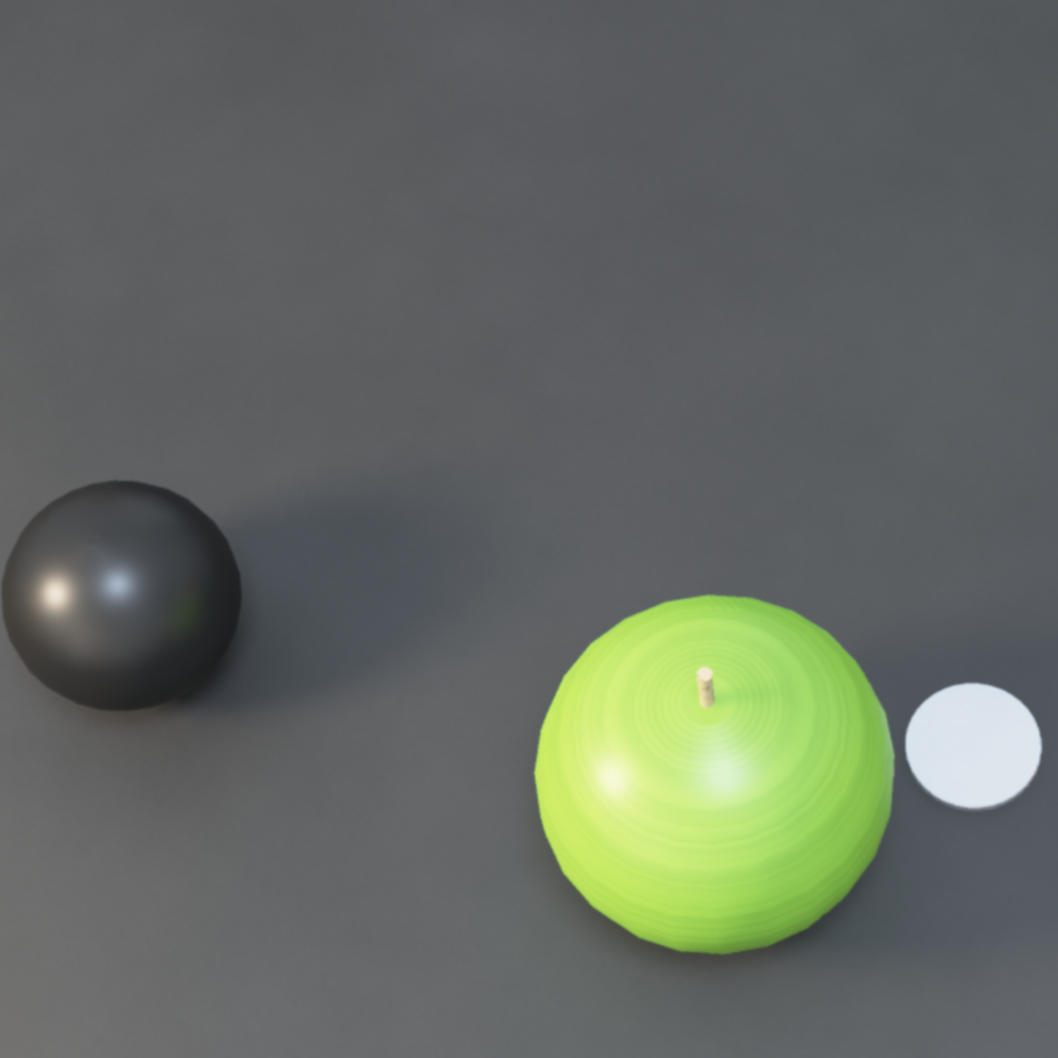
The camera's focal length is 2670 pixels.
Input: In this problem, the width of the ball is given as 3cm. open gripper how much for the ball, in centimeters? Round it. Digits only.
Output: 3
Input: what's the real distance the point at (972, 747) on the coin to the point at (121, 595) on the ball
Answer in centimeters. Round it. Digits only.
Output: 11
